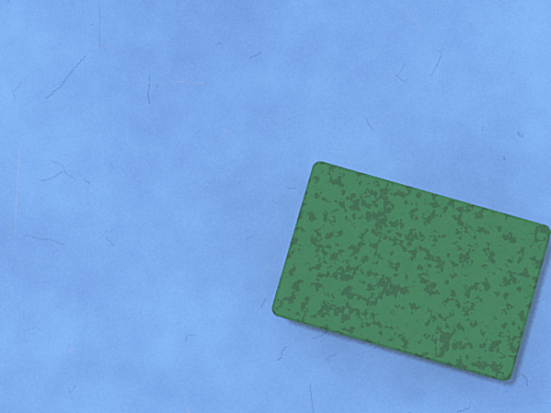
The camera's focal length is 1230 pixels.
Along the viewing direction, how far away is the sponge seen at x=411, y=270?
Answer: Approx. 51 cm
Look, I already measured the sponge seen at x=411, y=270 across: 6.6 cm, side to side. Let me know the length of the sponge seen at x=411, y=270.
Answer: Approx. 10.2 cm
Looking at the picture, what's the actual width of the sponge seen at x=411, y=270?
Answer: 6.6 cm
